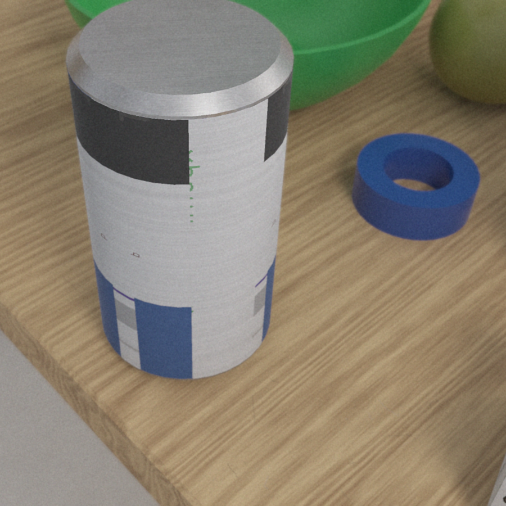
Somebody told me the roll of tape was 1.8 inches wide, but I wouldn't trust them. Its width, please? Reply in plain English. That'd be about 2.1 inches.
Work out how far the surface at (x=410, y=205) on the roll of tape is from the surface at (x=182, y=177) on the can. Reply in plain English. Around 5.8 inches, point to point.
